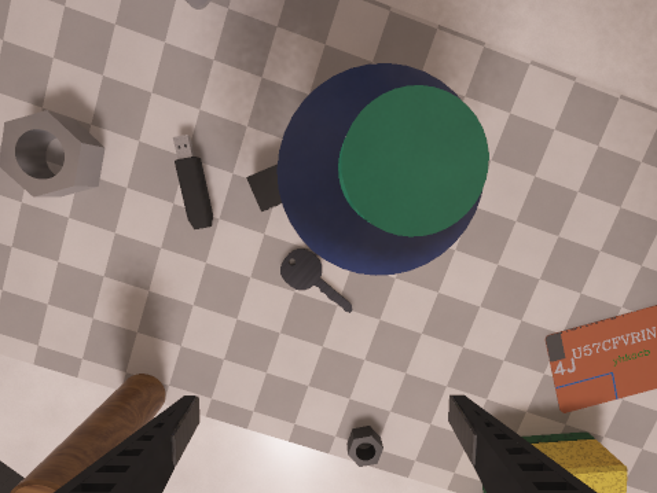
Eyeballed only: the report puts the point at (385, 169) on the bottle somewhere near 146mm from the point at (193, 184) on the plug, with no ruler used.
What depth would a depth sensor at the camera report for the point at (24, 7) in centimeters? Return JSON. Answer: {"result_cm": 18.7}
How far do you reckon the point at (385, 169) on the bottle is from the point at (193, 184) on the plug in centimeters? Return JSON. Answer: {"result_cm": 14.7}
